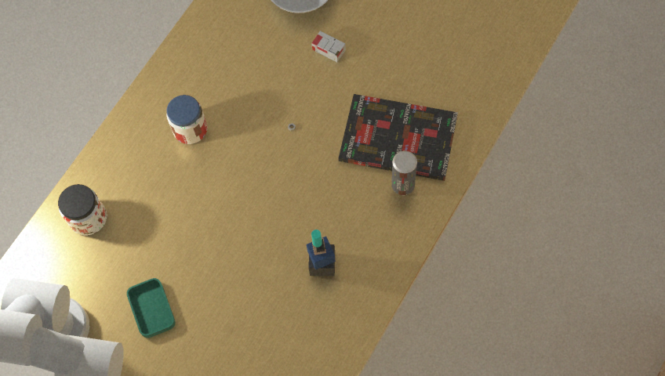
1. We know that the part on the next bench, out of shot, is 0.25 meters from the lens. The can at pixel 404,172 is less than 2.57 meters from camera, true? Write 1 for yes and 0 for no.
1
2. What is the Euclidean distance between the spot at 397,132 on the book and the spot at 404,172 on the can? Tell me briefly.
That's roughly 0.19 meters.
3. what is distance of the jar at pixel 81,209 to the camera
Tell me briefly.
2.25 meters.
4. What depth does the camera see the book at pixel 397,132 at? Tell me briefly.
2.4 meters, roughly.
